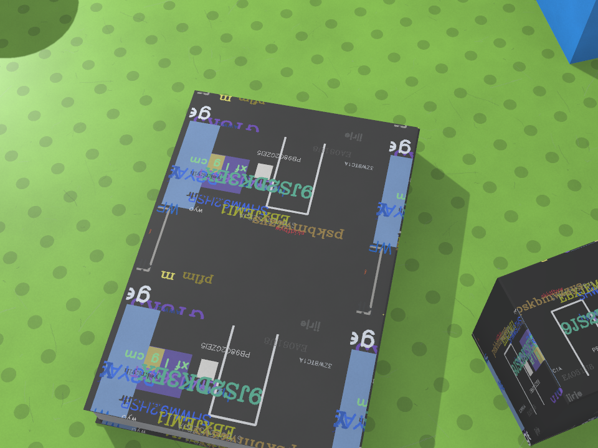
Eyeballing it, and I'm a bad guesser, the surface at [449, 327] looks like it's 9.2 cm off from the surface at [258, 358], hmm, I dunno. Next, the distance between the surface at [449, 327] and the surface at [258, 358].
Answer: That's roughly 10.6 cm.
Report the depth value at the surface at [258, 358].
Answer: Its depth is about 40.8 cm.
